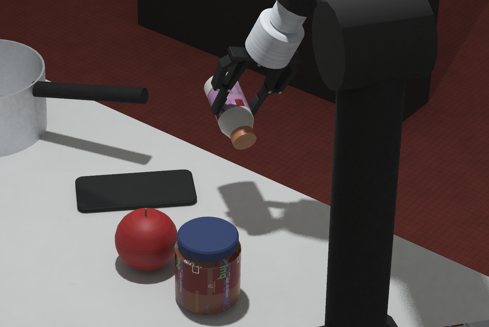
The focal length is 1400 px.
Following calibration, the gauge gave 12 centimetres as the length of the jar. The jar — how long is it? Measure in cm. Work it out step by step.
True size ≈ 12.0 cm (from the question)
There's nothing to calculate: the length is 12.0 cm.
